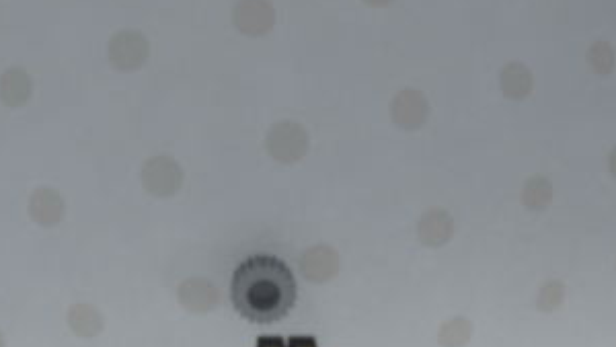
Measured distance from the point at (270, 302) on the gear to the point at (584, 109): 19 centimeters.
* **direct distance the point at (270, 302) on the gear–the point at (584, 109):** 19 centimeters.
